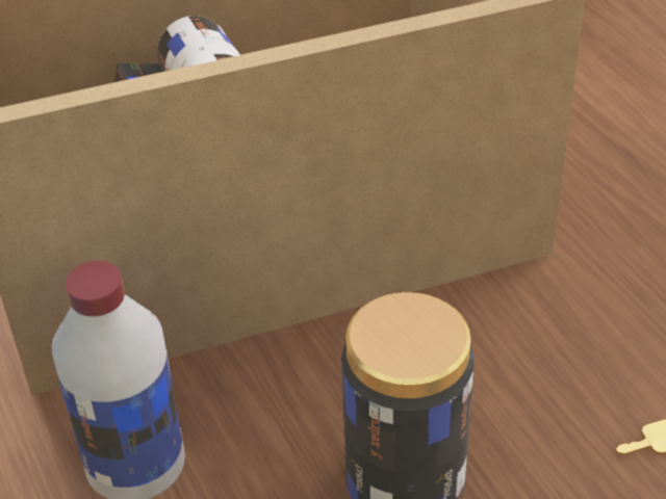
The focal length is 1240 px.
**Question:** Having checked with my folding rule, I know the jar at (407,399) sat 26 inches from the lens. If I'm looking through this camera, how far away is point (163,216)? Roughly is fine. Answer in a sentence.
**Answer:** The depth of point (163,216) is 30 inches.

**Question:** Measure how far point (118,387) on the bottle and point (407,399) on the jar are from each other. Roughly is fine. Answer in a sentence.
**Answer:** The direct distance between point (118,387) on the bottle and point (407,399) on the jar works out to 6 inches.

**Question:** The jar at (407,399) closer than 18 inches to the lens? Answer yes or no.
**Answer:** no

